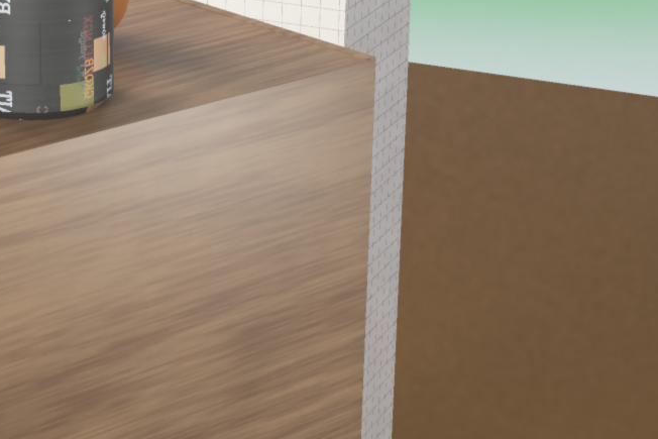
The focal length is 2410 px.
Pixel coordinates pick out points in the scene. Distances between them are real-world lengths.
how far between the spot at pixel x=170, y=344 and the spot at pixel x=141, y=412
~0.04 m

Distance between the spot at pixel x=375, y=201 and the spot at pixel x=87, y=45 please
~1.55 m

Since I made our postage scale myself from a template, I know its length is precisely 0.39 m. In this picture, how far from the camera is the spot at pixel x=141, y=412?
~1.32 m

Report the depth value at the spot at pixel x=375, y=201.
~2.79 m

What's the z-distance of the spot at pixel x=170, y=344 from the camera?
~1.32 m

